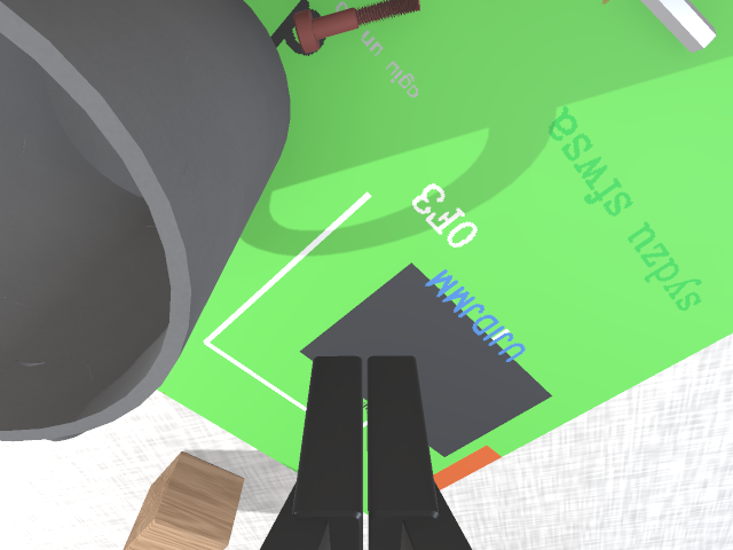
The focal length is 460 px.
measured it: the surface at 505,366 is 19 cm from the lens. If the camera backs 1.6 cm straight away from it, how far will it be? That would be 20.6 cm.
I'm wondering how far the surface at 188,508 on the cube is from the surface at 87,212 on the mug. Straight line: 14.2 cm.
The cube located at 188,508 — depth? Depth: 20.3 cm.
